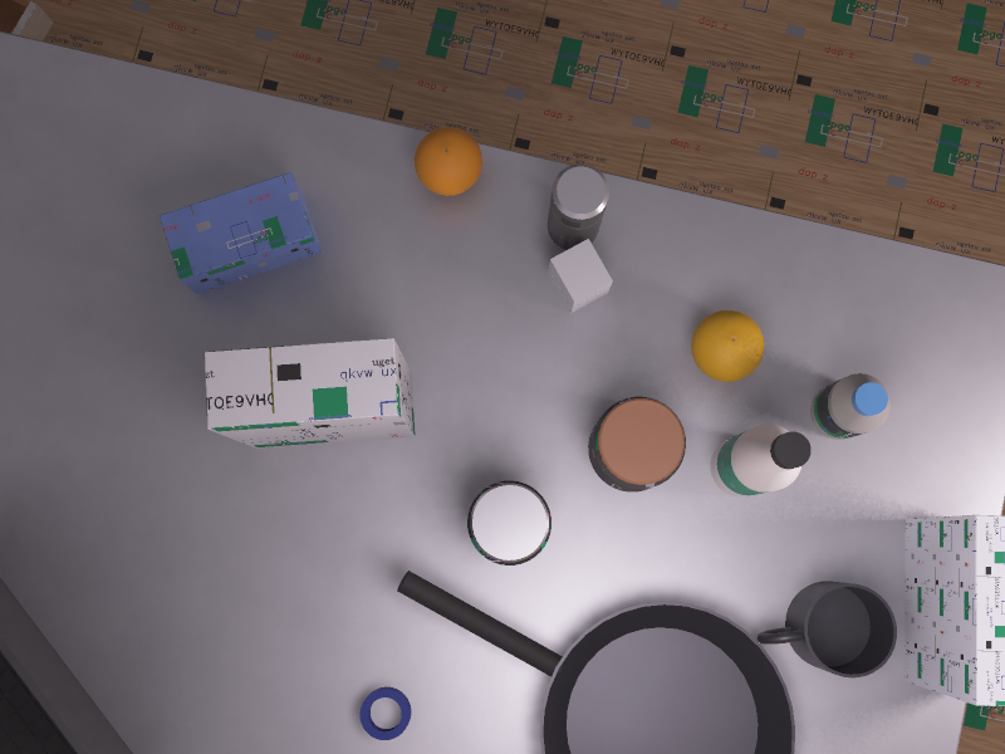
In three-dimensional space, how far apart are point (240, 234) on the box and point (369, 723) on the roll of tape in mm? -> My estimate is 486 mm.
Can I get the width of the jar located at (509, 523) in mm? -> That'd be about 74 mm.
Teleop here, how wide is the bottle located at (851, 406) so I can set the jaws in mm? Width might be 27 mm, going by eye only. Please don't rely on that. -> Probably around 54 mm.
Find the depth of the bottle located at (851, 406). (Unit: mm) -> Estimated at 1179 mm.
